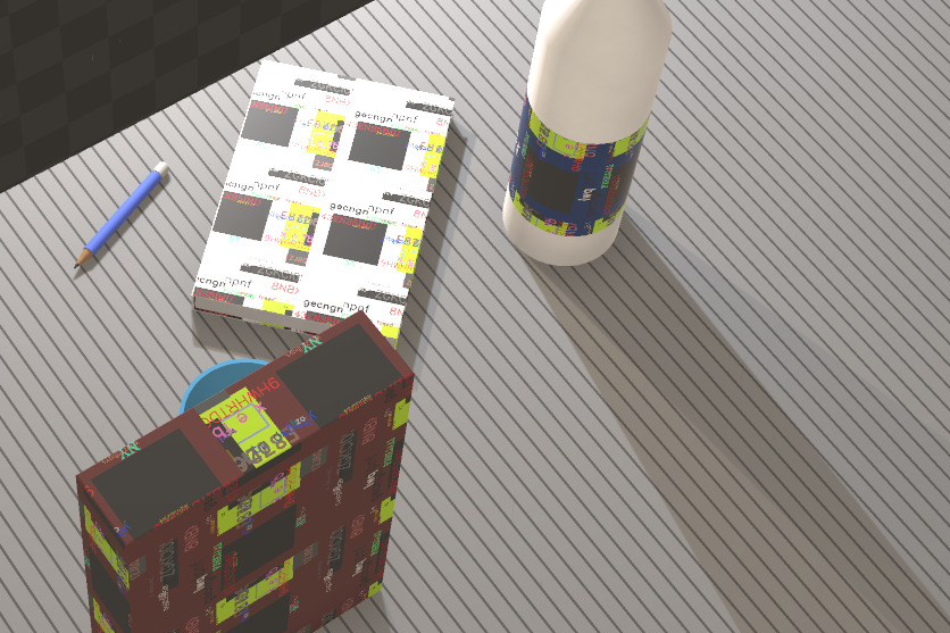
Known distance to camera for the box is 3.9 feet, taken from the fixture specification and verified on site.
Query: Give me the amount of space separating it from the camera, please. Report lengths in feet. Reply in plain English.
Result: Along the camera's viewing axis, the box is 3.9 feet out.
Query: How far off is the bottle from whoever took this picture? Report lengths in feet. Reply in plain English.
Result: Seen from the camera, the bottle lies at a depth of 4.5 feet.
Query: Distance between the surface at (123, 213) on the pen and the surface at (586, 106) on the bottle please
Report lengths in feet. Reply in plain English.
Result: The surface at (123, 213) on the pen and the surface at (586, 106) on the bottle are 1.1 feet apart.
